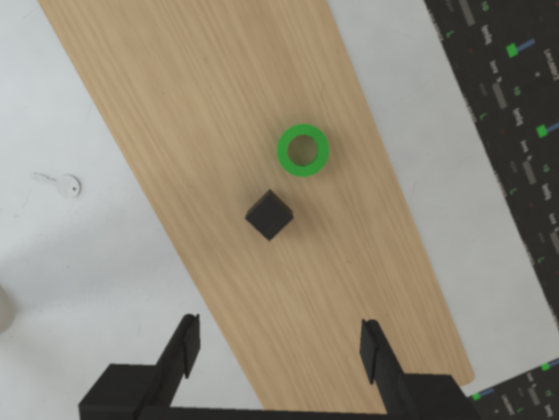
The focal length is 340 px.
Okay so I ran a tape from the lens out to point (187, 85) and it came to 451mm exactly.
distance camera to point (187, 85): 451mm
